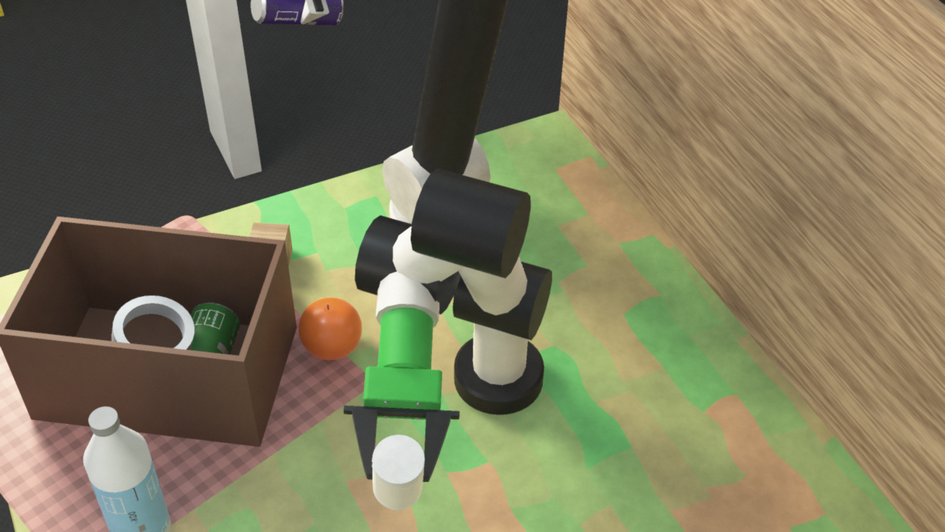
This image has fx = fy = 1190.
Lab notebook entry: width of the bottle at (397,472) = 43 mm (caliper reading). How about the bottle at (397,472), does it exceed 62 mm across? No.
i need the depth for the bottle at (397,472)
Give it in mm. 1012 mm.
